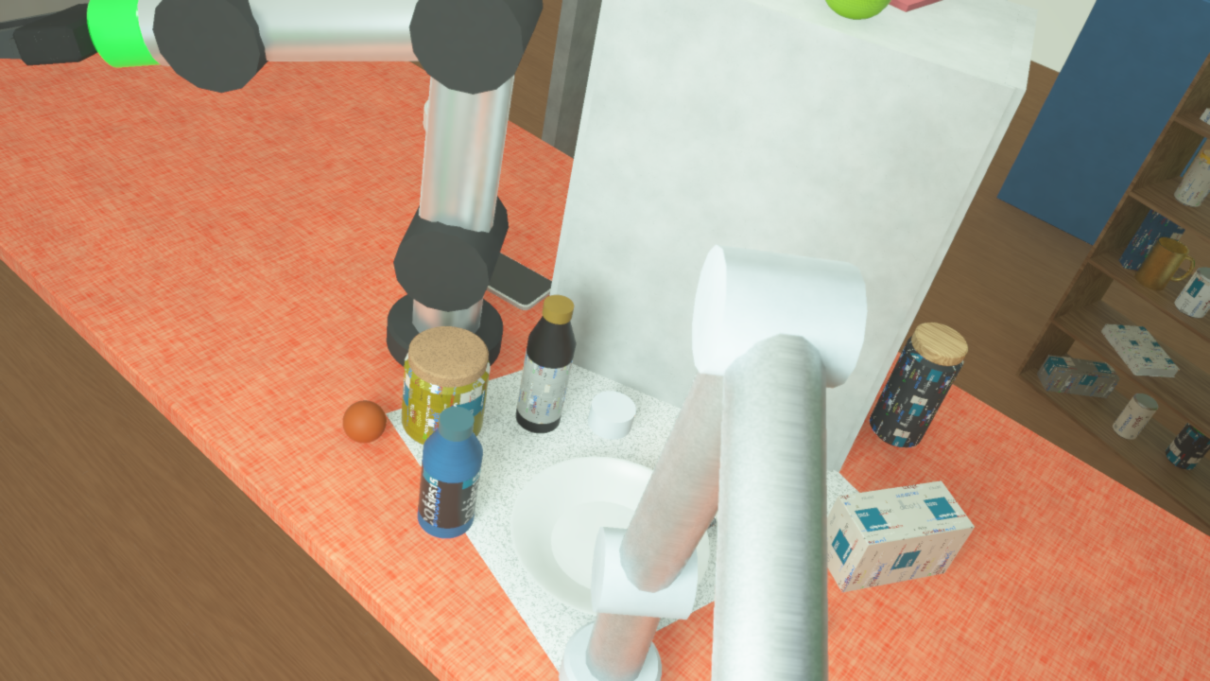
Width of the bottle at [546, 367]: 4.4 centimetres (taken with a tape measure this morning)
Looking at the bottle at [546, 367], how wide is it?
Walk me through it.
Physical span = 4.4 cm, as given
No estimate is needed, so the answer is 4.4 cm.
